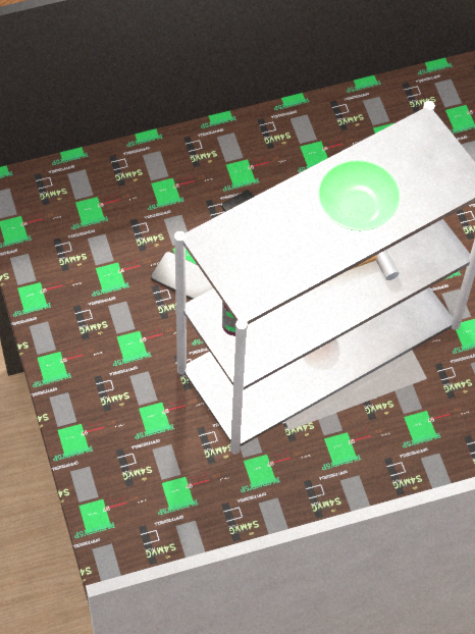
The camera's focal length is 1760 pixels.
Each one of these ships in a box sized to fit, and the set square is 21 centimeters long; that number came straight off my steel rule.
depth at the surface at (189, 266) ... 350 centimeters.
